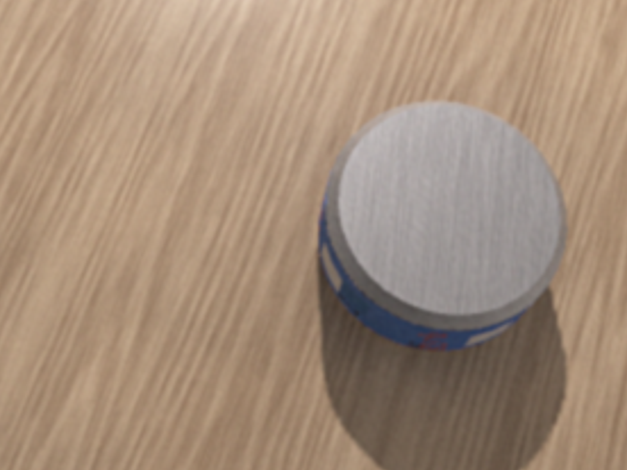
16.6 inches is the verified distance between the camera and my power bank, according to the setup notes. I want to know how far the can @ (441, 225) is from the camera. Maybe 13.5 inches.
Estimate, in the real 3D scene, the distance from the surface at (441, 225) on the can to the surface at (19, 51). About 6.7 inches.
